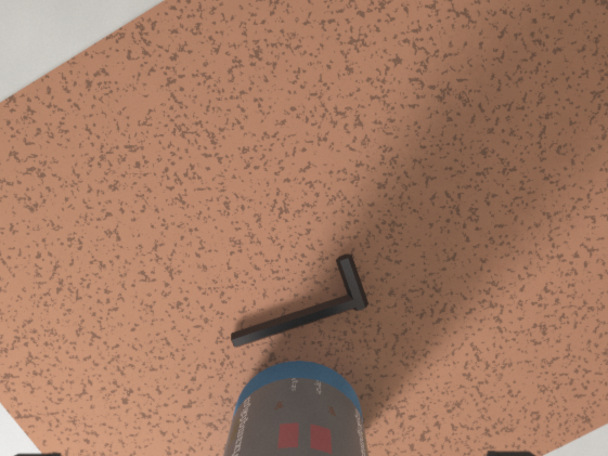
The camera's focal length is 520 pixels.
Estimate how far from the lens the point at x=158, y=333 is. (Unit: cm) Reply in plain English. In camera coordinates, the point at x=158, y=333 has a depth of 23.6 cm.
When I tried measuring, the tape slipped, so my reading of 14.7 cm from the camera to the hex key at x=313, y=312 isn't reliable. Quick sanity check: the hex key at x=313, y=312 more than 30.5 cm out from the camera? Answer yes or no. No
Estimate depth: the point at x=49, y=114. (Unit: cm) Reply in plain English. The z-distance from the camera to the point at x=49, y=114 is 21.3 cm.
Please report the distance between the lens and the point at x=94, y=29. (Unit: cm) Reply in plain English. The distance from the camera to the point at x=94, y=29 is 20.5 cm.
